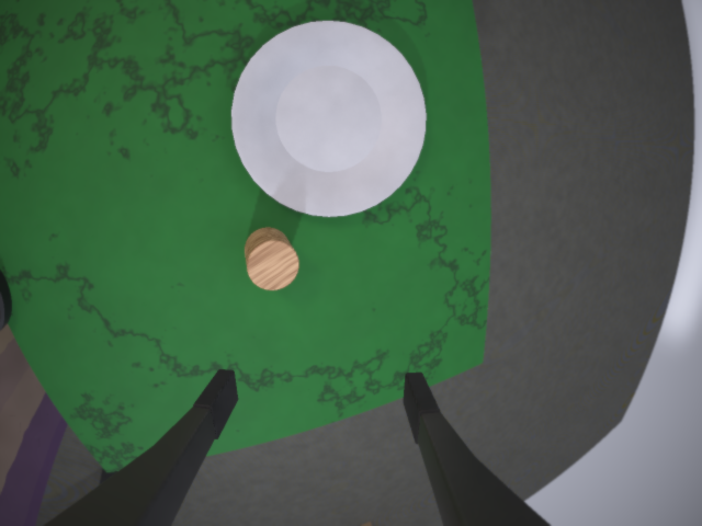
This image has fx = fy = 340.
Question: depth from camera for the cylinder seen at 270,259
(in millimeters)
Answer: I'd estimate 261 mm.

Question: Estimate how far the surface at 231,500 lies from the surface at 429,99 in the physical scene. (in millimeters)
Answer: ~2159 mm

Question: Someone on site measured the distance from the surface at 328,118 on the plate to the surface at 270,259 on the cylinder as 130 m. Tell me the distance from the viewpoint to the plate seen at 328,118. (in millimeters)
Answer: 279 mm from the camera.

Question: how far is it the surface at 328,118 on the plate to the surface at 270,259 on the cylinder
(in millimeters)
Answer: It looks closer to 131 mm, so I'd double-check that 130 m.

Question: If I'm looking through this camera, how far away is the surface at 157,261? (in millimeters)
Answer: I'd say 272 mm.

